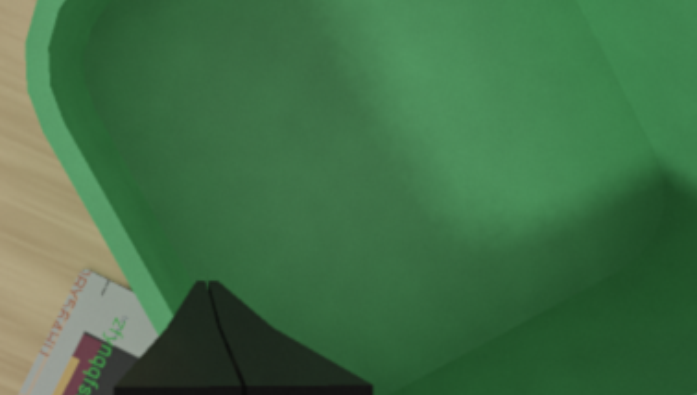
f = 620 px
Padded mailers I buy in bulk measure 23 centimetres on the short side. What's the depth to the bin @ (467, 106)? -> The camera sees the bin @ (467, 106) at a depth of 26.7 centimetres.
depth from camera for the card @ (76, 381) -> In camera coordinates, the card @ (76, 381) has a depth of 24.8 centimetres.
